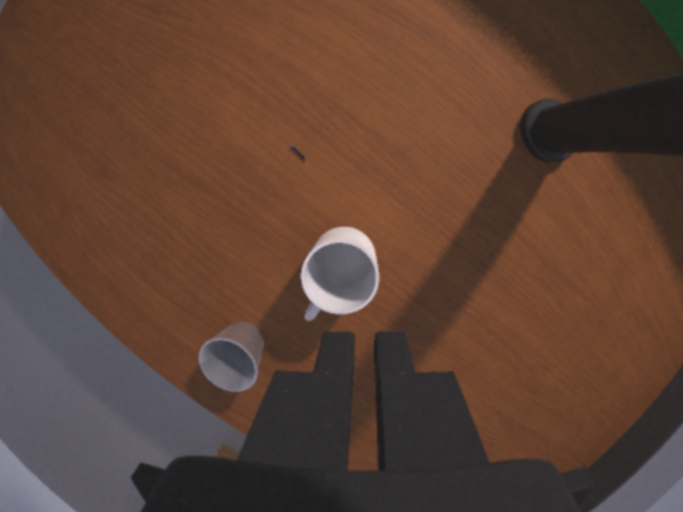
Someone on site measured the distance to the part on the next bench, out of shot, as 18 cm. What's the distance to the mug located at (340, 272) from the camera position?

44.4 cm.

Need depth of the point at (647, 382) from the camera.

47 cm.

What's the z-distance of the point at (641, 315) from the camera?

43.6 cm.

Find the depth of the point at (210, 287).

46.6 cm.

